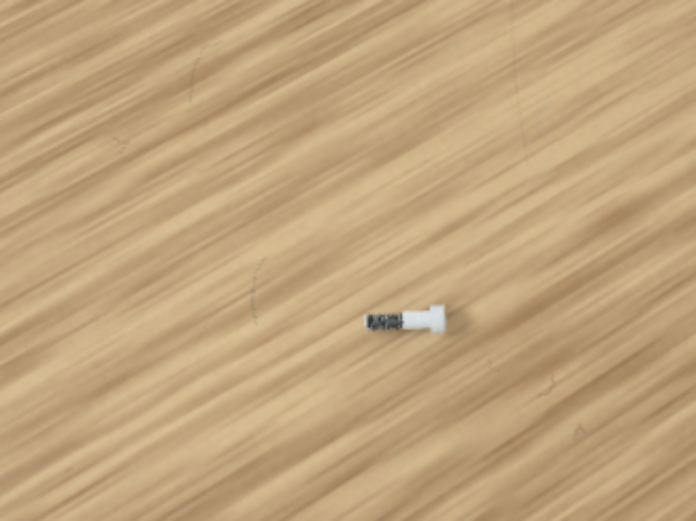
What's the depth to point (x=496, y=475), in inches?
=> 7.9 in
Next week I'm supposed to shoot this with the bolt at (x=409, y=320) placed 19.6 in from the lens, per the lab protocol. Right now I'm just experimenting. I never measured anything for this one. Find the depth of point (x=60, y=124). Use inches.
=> 9.9 in
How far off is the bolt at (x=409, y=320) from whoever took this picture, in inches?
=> 8.4 in
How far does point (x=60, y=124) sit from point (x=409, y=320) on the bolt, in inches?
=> 4.7 in
